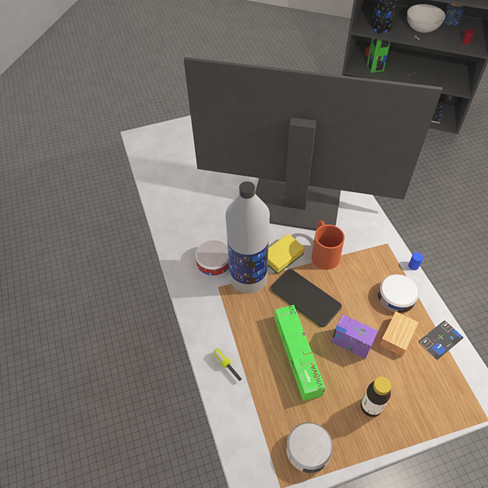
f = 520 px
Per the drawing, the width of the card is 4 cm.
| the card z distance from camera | 84 cm |
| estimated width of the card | 4 cm |
